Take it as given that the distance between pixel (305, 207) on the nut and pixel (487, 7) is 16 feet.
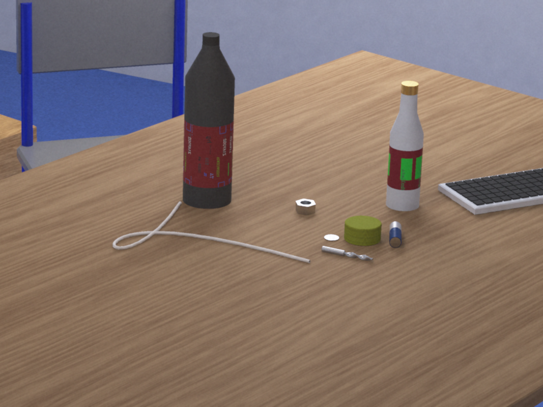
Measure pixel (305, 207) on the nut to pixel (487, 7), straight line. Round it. 16 feet
